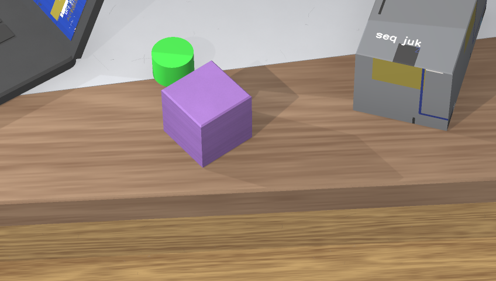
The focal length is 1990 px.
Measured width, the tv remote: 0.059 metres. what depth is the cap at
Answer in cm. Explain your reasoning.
True size ~ 3.2 cm
Opposite edges: (152, 62), (194, 60)
Apparent size = sqrt((194 - 152)**2 + (62 - 60)**2) = 42 px
Distance from the camera = focal length * true size / apparent size = 1990 * 3.2 / 42 = 151.6 cm
